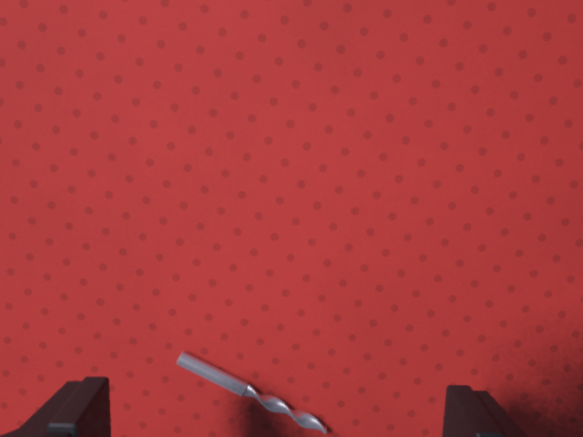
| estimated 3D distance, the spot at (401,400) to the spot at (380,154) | 9 cm |
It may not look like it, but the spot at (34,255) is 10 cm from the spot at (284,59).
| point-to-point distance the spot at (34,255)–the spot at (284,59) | 10 cm |
